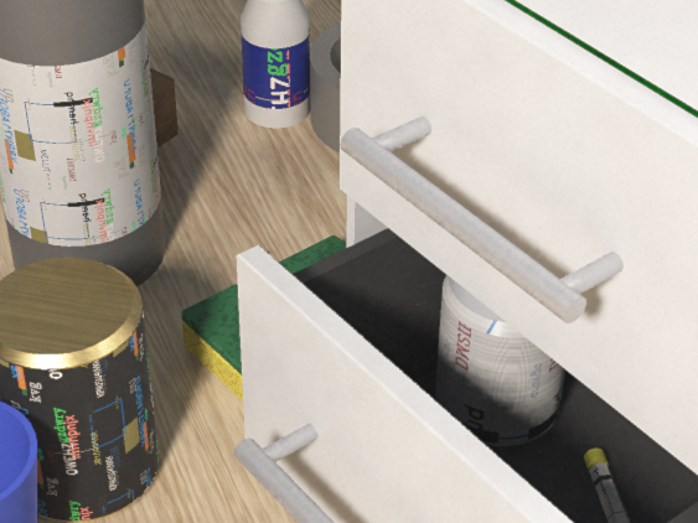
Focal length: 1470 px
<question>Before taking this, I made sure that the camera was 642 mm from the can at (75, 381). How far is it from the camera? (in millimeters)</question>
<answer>642 mm.</answer>
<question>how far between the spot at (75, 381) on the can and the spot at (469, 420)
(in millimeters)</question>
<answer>Approx. 197 mm.</answer>
